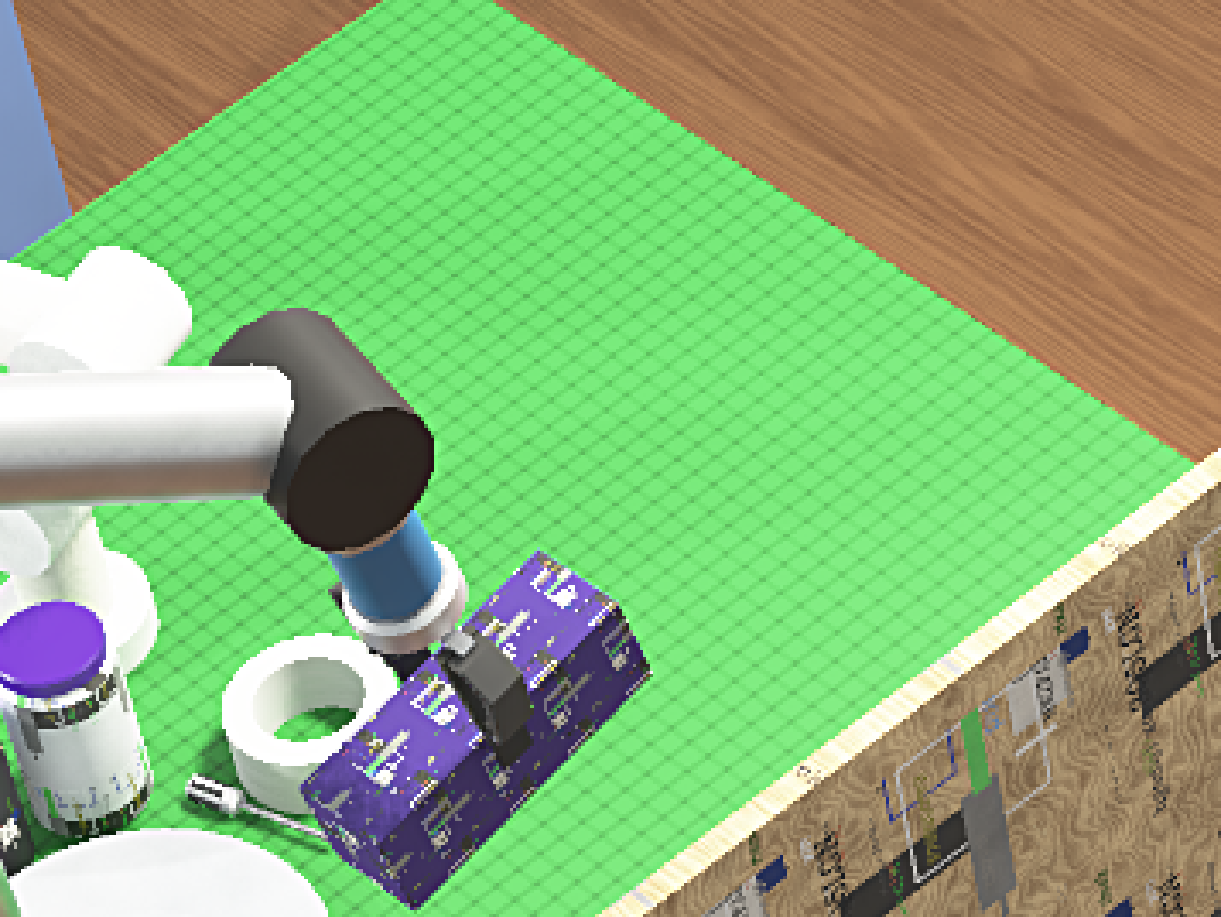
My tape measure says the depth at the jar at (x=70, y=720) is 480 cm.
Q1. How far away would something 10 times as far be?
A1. 4800 cm

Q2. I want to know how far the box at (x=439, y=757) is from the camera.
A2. 433 cm

